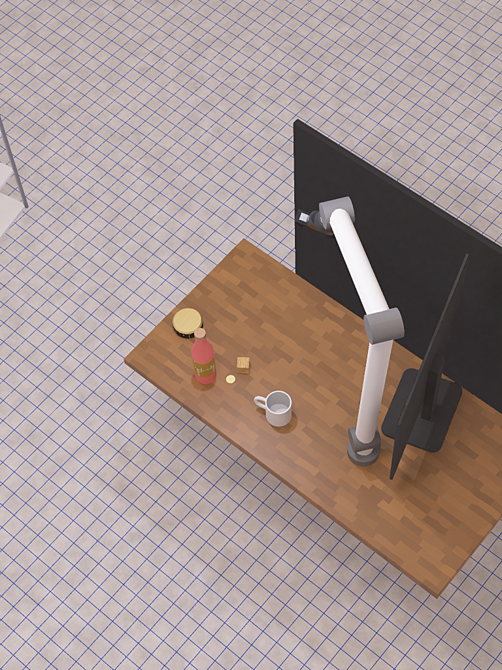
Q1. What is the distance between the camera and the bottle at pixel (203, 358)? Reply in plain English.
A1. The camera is separated from the bottle at pixel (203, 358) by 3.54 m.

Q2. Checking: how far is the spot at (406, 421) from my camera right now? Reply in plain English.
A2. The distance from the camera to the spot at (406, 421) is 3.25 m.

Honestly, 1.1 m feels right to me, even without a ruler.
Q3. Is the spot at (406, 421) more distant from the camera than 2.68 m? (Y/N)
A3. Y

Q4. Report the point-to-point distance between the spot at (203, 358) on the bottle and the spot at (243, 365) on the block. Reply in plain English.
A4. A straight line from the spot at (203, 358) on the bottle to the spot at (243, 365) on the block would be 0.15 m long.

